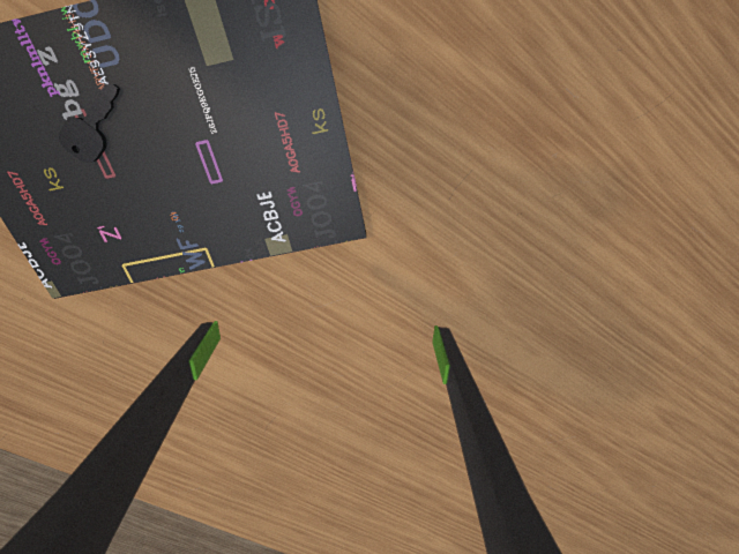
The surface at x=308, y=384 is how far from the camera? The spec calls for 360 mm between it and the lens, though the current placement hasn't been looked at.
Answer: Around 282 mm.
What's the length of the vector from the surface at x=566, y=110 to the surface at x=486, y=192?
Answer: Around 59 mm.
